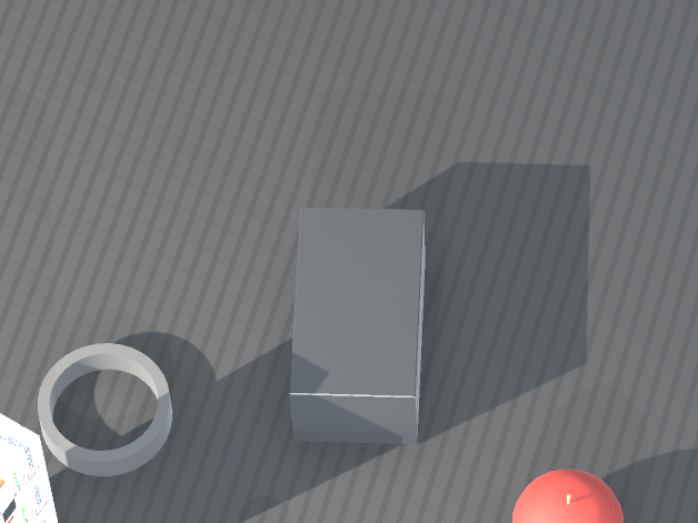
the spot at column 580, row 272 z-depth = 9.8 ft
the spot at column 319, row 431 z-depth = 9.6 ft
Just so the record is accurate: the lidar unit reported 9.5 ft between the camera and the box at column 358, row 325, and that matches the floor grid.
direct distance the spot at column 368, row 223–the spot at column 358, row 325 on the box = 0.3 ft
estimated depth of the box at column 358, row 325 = 9.5 ft
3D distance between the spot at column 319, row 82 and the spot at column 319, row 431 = 1 ft
